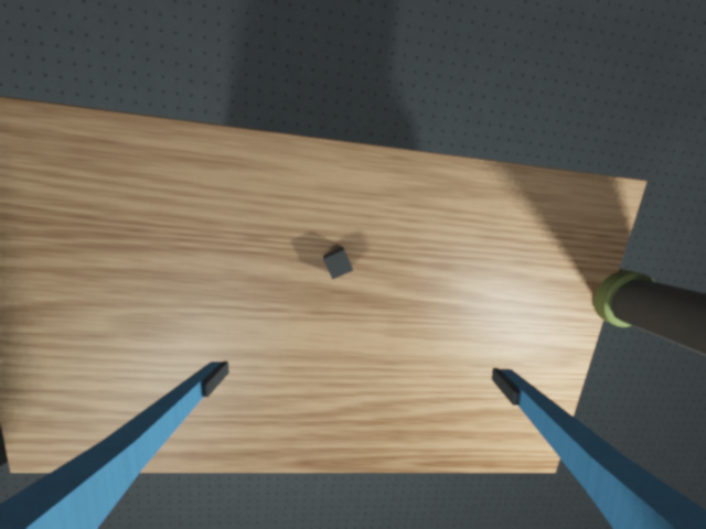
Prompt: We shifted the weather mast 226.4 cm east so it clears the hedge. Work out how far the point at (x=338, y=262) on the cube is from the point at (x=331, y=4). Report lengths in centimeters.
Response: ~129.3 cm

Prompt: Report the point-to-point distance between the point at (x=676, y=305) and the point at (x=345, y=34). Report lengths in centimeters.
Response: ~135.3 cm

